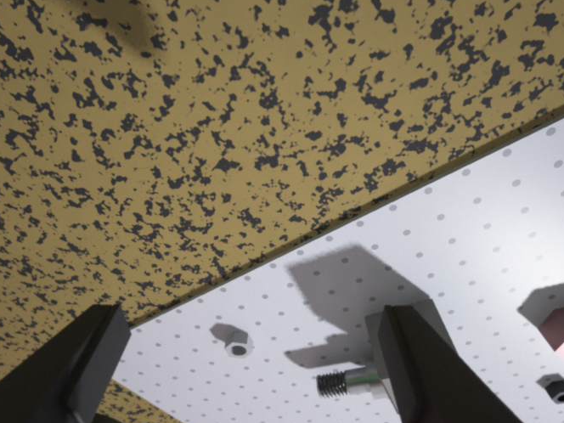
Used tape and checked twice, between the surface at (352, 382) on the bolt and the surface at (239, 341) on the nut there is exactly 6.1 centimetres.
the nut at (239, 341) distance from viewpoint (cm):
16.3
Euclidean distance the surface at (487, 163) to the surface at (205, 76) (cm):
9.9
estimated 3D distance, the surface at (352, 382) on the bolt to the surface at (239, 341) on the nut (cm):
6.1
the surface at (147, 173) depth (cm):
12.3
